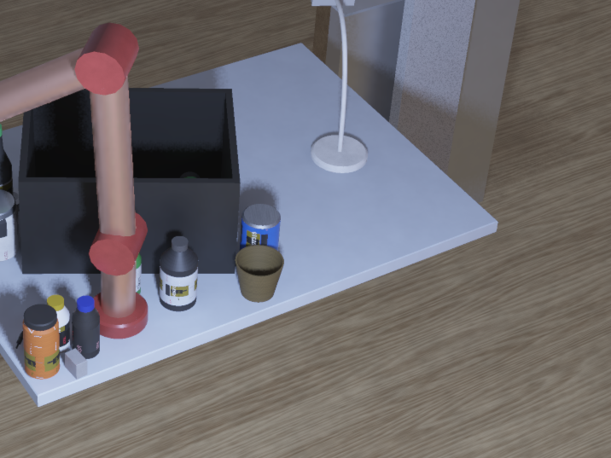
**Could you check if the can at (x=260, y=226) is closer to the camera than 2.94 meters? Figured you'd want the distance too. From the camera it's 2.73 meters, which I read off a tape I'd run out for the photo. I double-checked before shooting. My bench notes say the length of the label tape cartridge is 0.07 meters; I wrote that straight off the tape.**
Yes.

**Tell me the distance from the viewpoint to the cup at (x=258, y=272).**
That's 2.76 meters.

